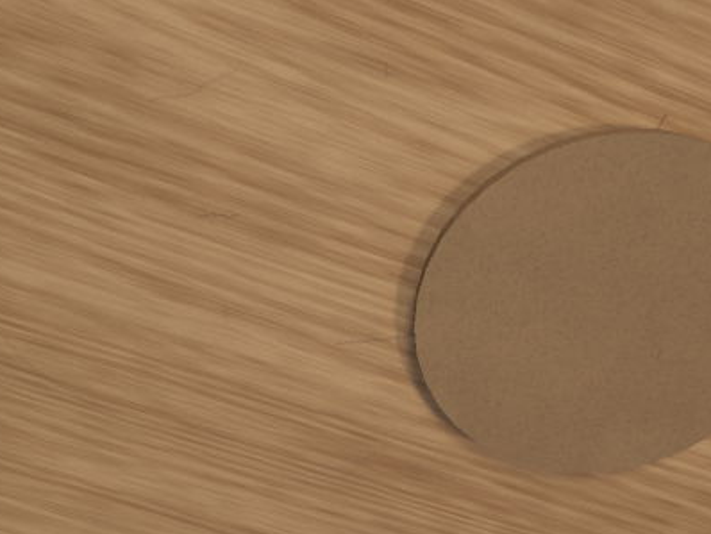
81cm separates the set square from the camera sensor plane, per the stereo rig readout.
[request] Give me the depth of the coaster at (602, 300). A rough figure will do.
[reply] The coaster at (602, 300) sits about 22cm away.
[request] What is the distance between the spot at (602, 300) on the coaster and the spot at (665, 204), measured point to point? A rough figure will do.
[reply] About 3cm, straight-line.
